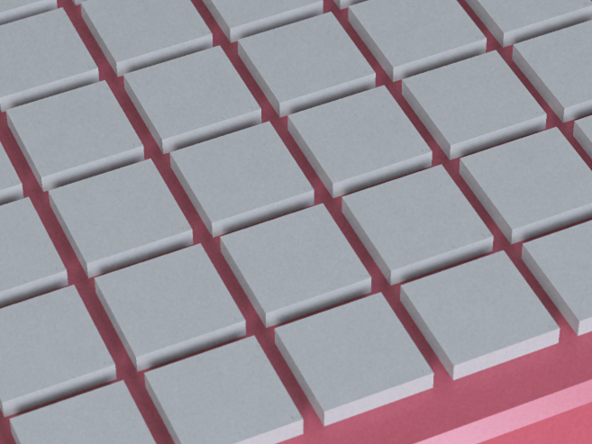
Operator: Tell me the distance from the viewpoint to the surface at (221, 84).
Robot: ~0.333 meters.
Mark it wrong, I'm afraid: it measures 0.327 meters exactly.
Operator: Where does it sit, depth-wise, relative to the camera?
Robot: 0.327 meters.
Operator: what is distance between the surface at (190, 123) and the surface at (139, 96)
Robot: ~0.01 meters.
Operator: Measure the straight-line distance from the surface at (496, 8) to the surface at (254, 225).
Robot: ~0.059 meters.
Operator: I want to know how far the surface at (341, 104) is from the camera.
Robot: ~0.324 meters.
